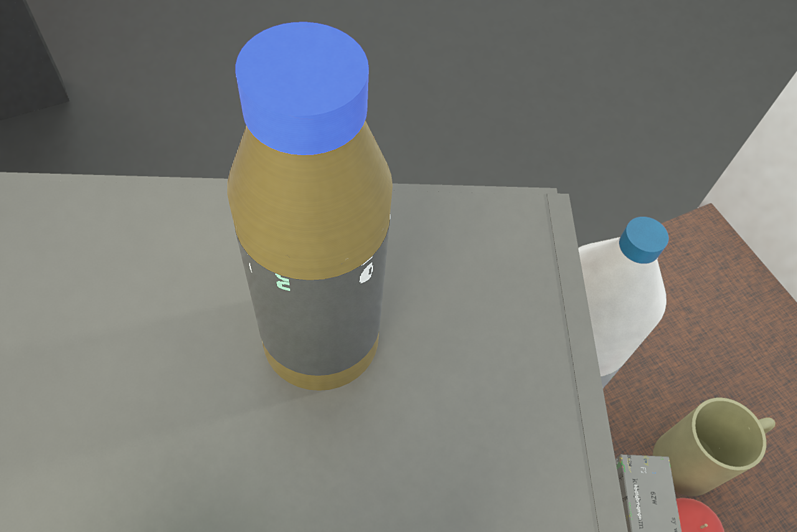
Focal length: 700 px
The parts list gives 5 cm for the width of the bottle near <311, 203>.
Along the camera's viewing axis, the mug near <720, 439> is 82 cm out.
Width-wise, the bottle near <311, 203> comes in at 5 cm.
